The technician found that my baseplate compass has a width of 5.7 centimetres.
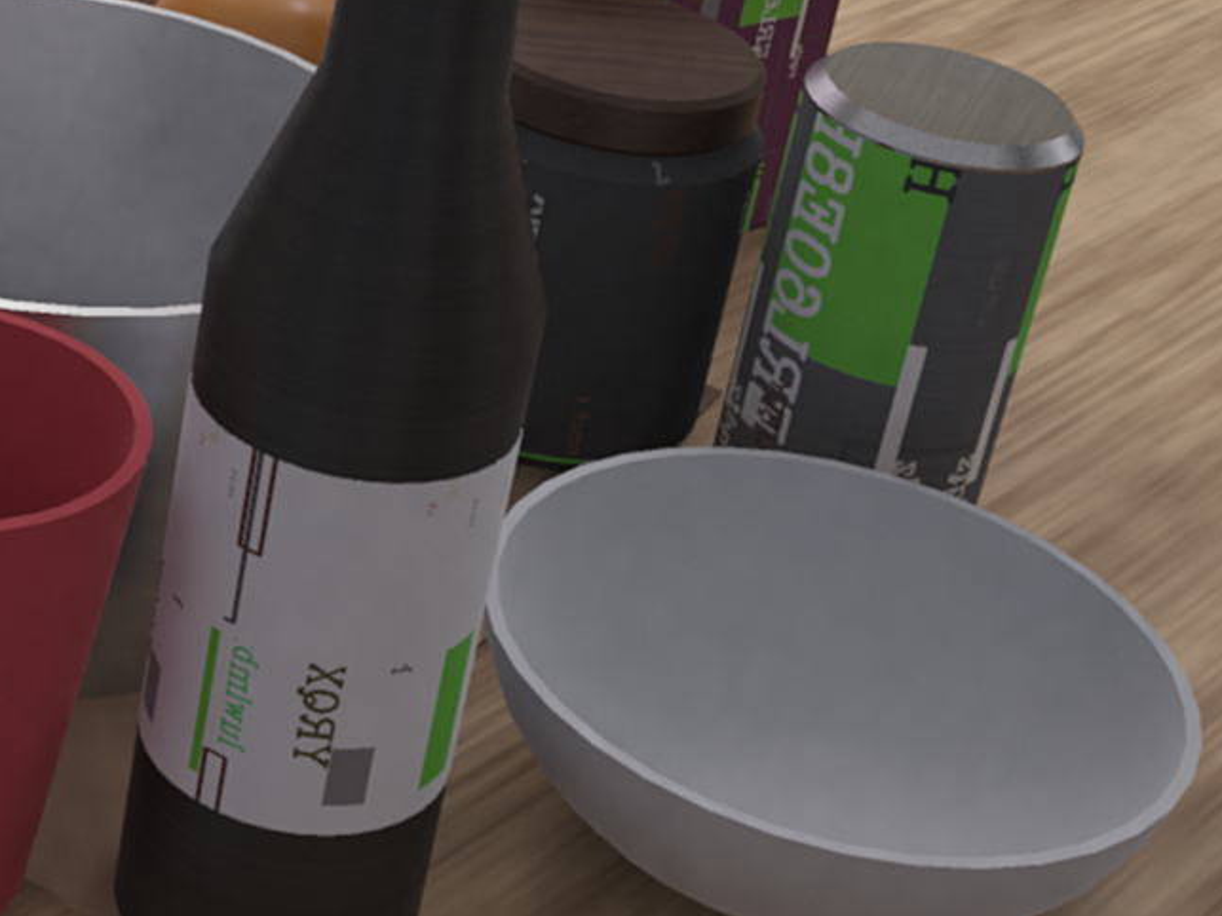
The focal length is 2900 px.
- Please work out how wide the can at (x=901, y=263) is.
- 6.5 centimetres.
